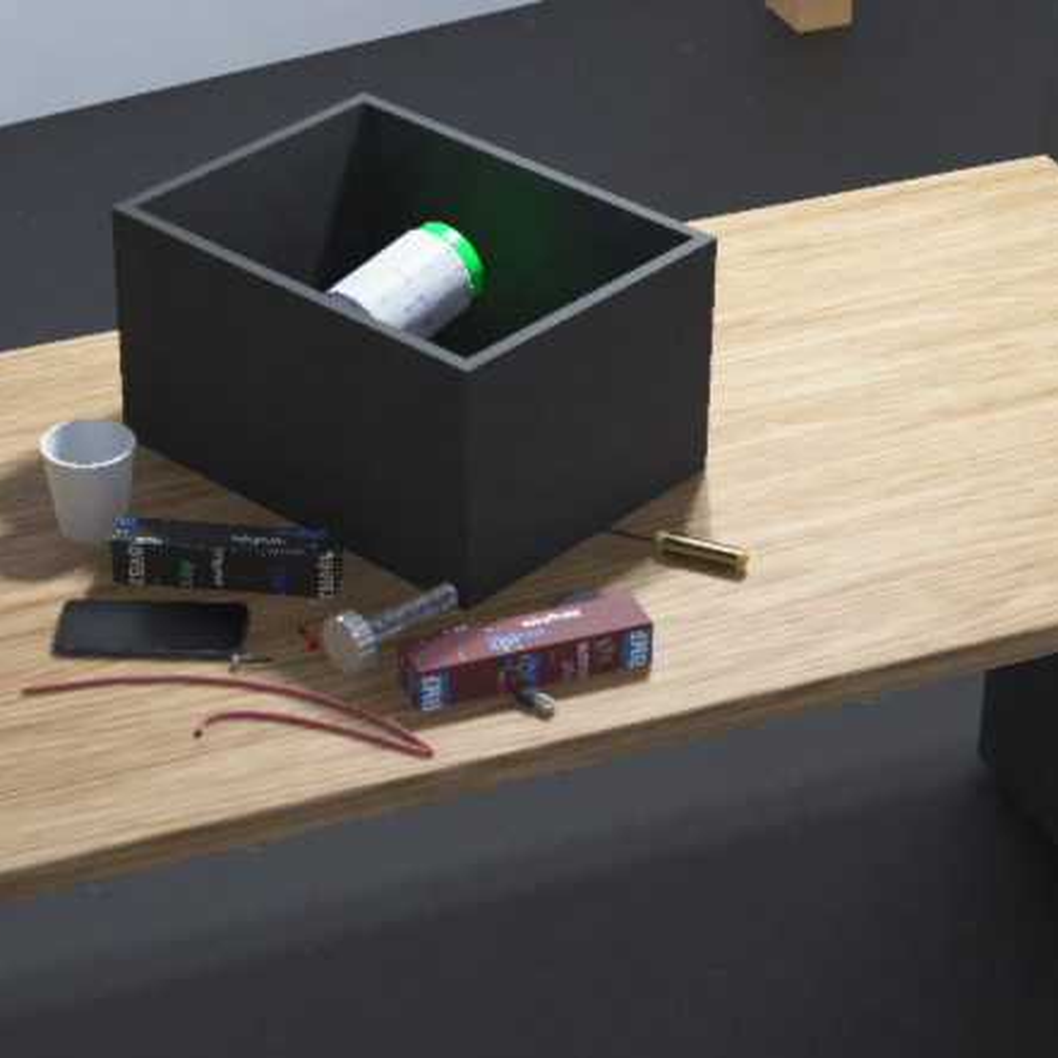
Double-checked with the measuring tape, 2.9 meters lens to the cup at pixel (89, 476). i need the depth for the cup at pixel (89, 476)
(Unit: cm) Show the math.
Distance from the camera = 290.0 cm (your figure)
So the depth is 290.0 cm.
